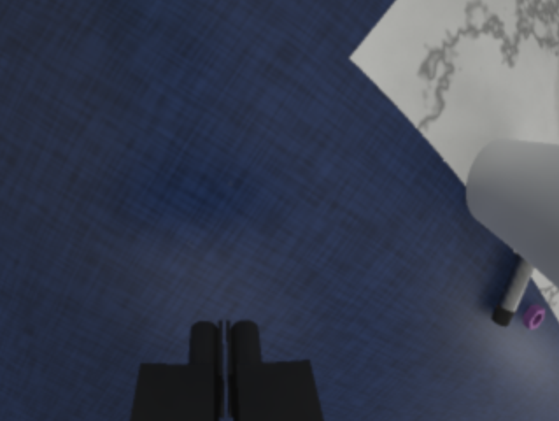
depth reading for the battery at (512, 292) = 0.214 metres.
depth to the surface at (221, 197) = 0.164 metres.
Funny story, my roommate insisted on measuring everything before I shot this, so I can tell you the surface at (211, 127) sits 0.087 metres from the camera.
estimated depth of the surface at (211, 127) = 0.087 metres.
